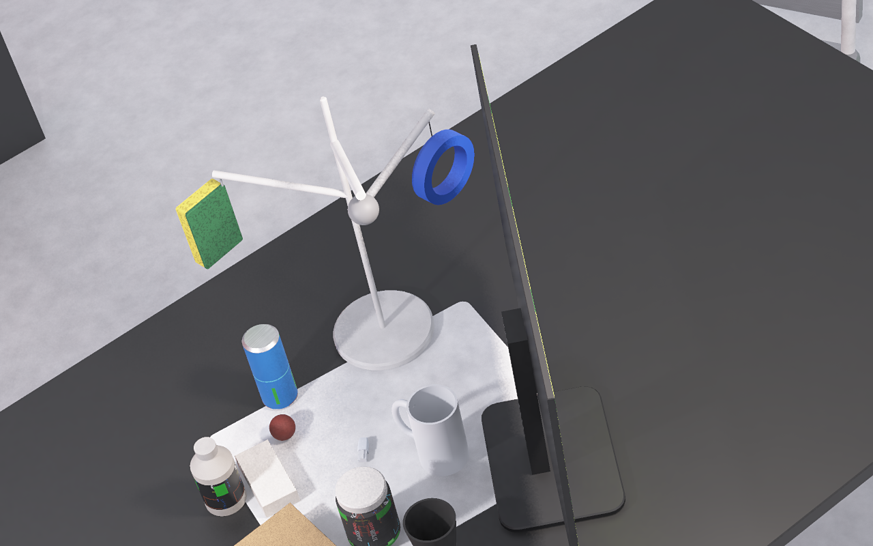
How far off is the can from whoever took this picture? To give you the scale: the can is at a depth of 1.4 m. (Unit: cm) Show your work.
Depth = 140.0 cm (as stated)
So the depth is 140.0 cm.
